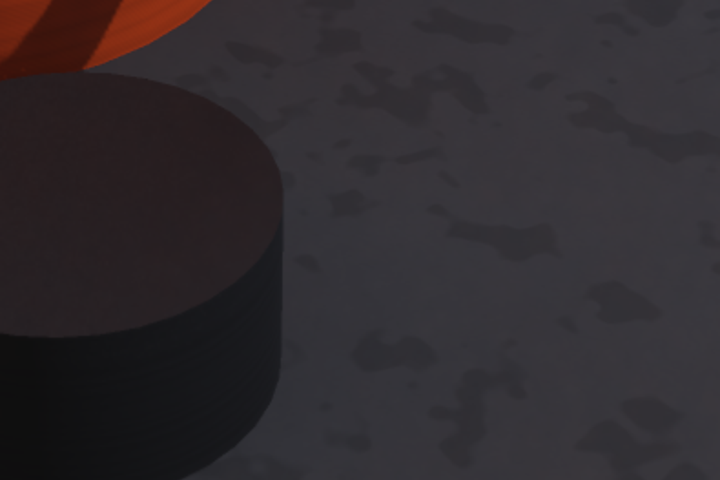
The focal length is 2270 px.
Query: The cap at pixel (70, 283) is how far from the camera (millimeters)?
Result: 217 millimeters
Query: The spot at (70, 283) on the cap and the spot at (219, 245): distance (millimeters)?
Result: 15 millimeters
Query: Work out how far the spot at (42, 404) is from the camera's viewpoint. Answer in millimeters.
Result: 217 millimeters
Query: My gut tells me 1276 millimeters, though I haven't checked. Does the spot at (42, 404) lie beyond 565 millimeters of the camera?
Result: no
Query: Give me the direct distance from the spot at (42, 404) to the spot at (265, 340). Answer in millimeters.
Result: 25 millimeters
